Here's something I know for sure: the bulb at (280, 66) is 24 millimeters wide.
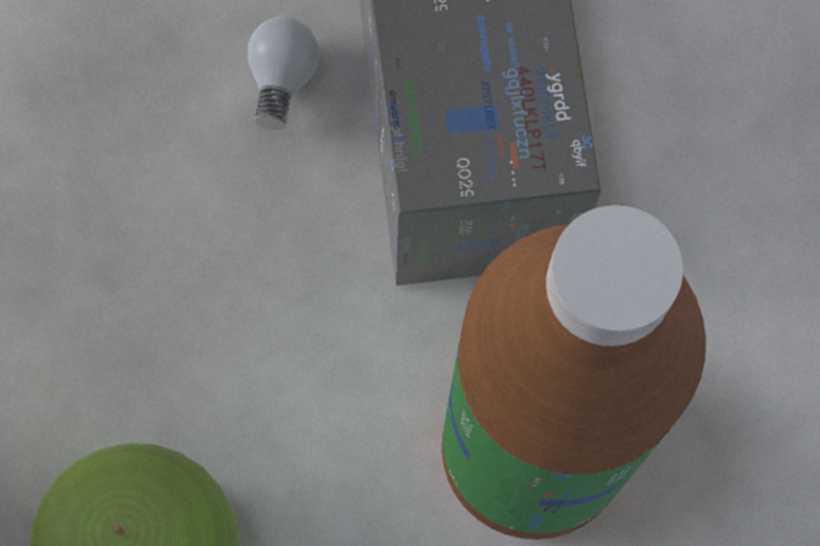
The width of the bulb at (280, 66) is 24 millimeters.
